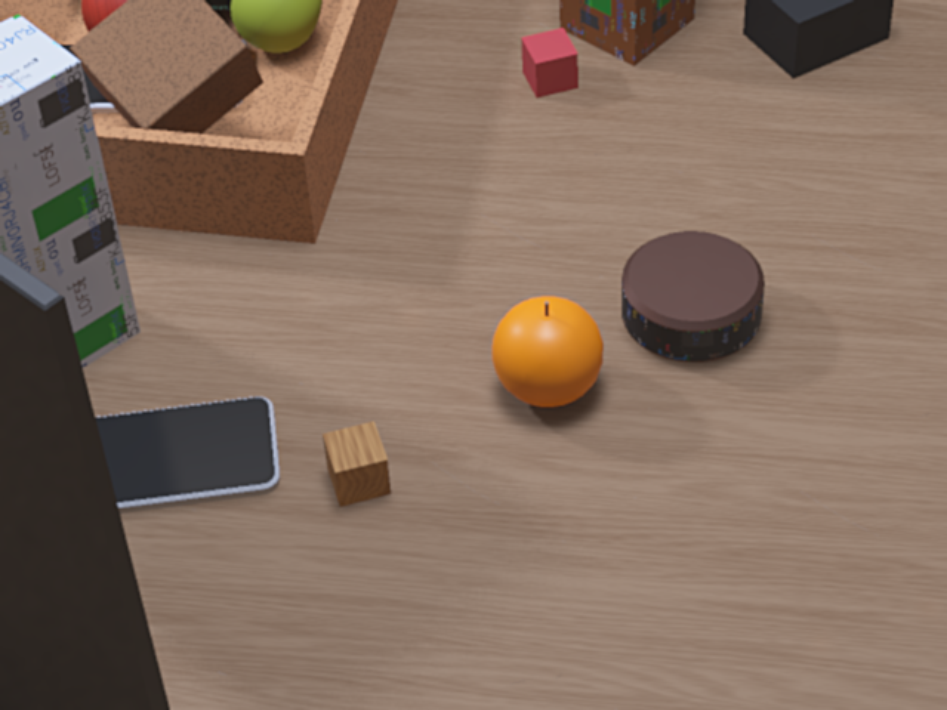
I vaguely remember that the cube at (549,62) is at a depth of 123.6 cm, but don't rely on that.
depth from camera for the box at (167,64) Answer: About 131.4 cm.
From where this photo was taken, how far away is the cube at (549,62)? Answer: About 140.7 cm.
